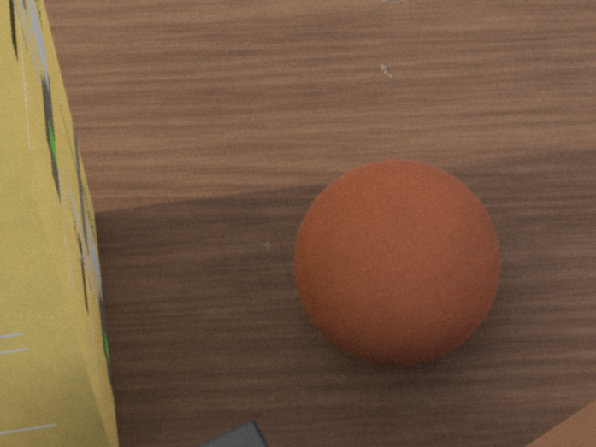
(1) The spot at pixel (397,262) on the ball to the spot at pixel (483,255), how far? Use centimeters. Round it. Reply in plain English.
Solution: Straight-line distance, the spot at pixel (397,262) on the ball to the spot at pixel (483,255): 2 centimeters.
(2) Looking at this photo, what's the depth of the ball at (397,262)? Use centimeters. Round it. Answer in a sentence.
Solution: The distance between the lens and the ball at (397,262) is 26 centimeters.
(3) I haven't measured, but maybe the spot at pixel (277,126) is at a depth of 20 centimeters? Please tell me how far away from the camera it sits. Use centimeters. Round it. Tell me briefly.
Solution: The depth of the spot at pixel (277,126) is 33 centimeters.
